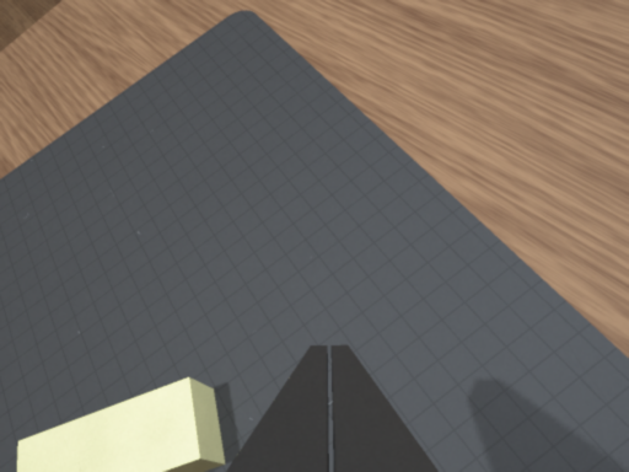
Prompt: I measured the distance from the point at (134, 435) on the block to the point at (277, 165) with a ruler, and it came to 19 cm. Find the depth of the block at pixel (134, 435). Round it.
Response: ~27 cm

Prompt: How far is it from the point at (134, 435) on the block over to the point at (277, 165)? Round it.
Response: 19 cm

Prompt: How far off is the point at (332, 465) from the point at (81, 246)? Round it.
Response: ~24 cm

